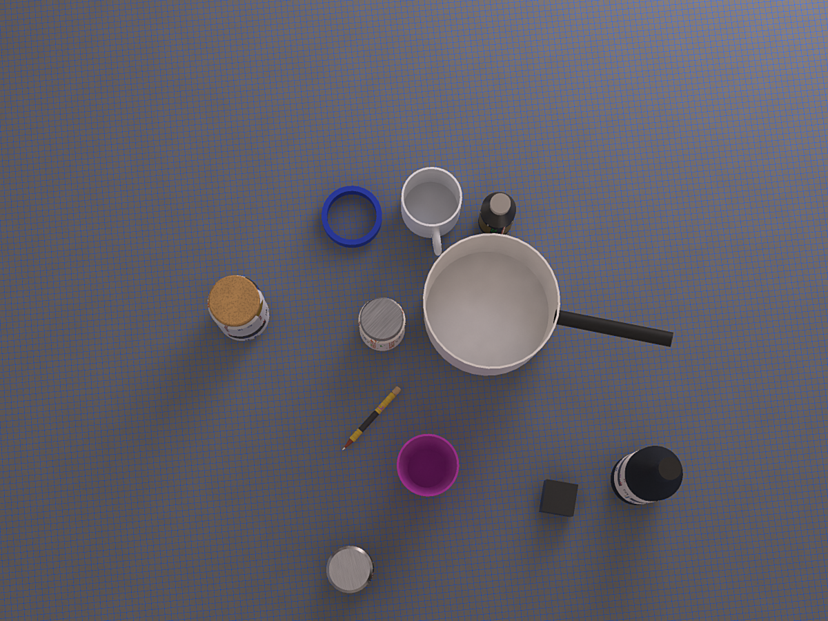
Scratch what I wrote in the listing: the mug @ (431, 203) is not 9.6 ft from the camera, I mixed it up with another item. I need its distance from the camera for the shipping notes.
8 ft.
